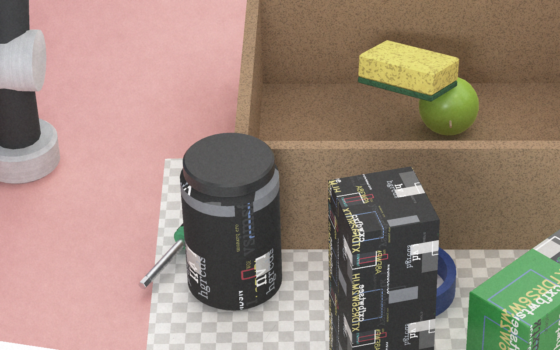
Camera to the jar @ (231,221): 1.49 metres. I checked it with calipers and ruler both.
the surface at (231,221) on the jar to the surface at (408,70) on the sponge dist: 0.32 metres.
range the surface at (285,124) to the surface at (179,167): 0.14 metres.
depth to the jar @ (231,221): 1.49 metres.
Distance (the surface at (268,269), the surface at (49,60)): 0.52 metres.
